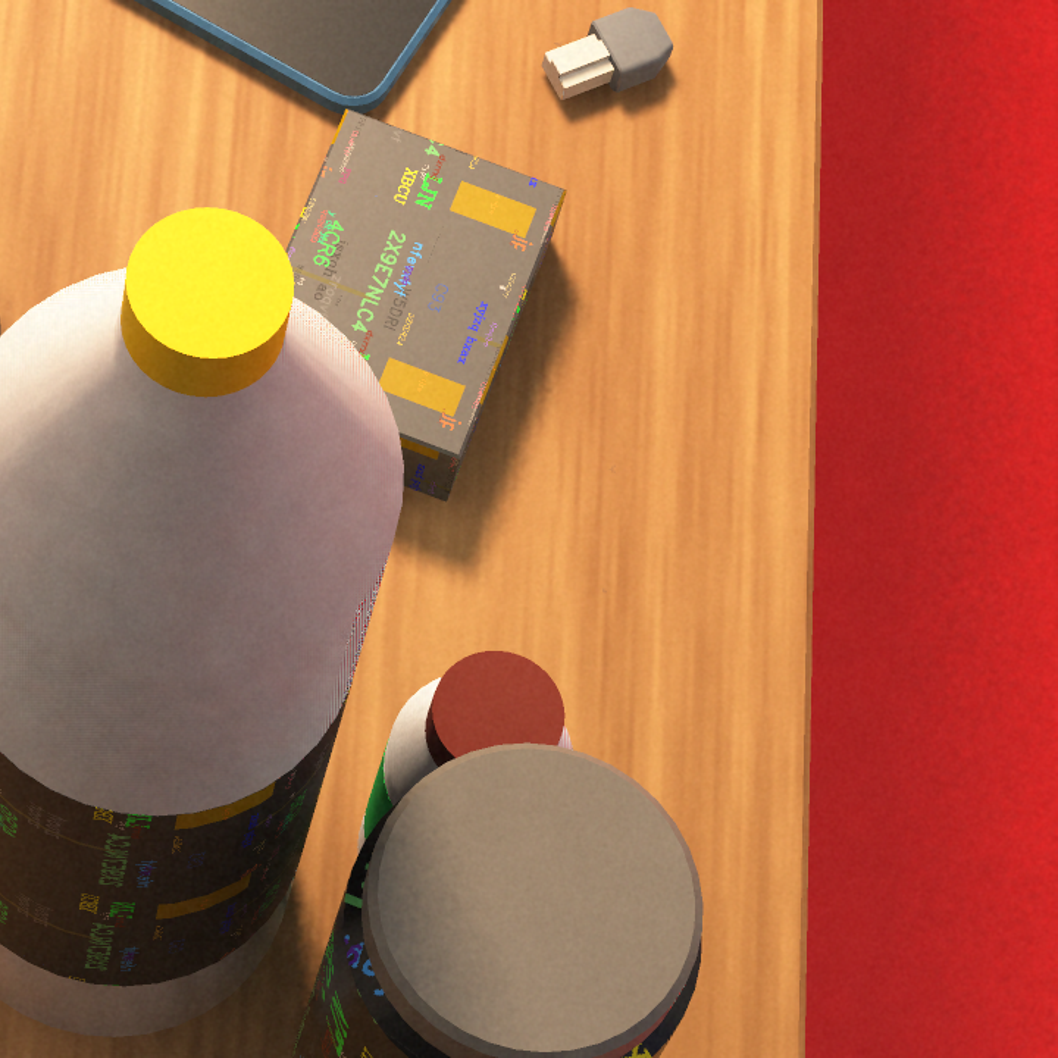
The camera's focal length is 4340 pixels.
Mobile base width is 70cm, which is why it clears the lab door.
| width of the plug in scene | 2cm |
